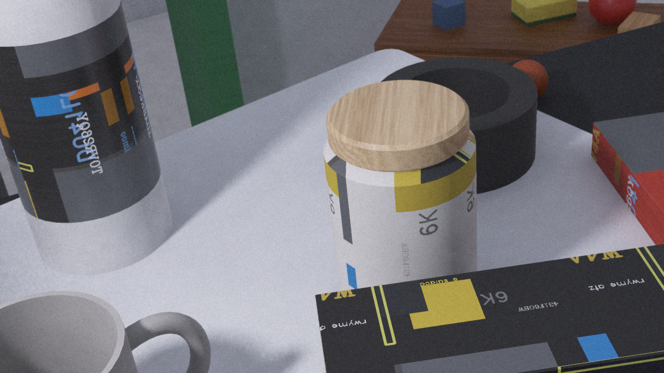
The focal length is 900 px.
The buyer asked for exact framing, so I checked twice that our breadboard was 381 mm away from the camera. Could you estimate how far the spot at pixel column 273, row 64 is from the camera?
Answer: Approx. 2157 mm
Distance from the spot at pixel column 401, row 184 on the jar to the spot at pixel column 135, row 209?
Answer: Approx. 196 mm
